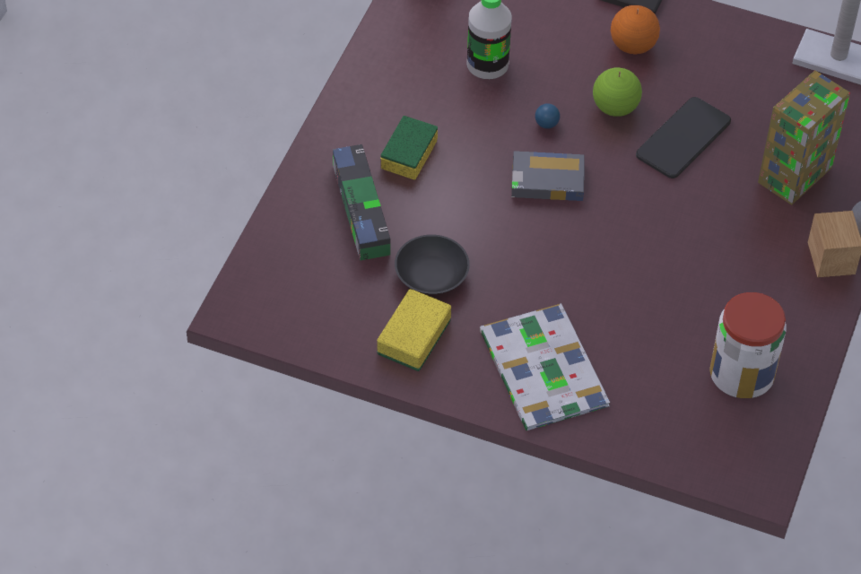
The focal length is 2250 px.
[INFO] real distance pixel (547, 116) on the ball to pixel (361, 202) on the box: 0.32m
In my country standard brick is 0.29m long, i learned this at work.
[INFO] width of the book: 0.12m
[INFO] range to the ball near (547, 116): 3.32m
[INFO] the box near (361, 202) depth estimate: 3.21m
